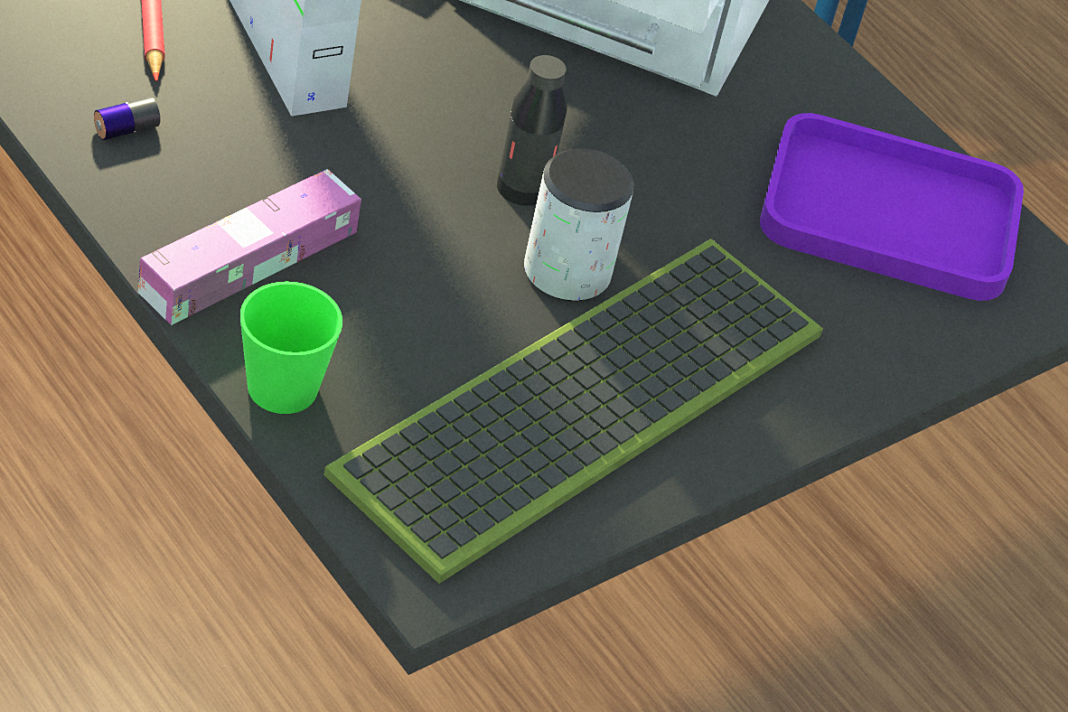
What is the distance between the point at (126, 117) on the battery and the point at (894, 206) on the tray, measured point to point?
~67 cm
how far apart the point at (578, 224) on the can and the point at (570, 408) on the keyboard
~15 cm
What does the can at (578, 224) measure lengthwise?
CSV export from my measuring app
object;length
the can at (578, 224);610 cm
That 610 cm doesn't fit this picture. I'd estimate 13 cm.
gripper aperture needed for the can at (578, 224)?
~7 cm
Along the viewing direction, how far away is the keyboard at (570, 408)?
~195 cm
